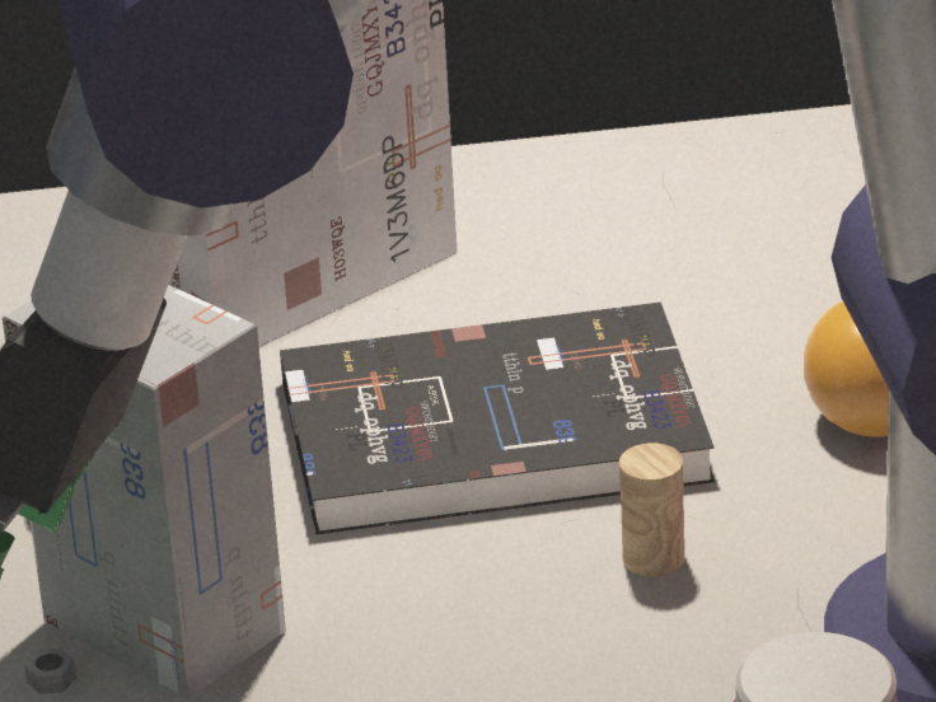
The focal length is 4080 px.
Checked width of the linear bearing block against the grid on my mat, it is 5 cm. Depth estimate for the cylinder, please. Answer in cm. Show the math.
Actual span ~ 2.8 cm
Opposite edges: (621, 511), (683, 508)
Span in pixels = sqrt((683 - 621)**2 + (511 - 508)**2) = 62 px
Distance = focal length * actual span / span in pixels = 4080 * 2.8 / 62 = 184.3 cm
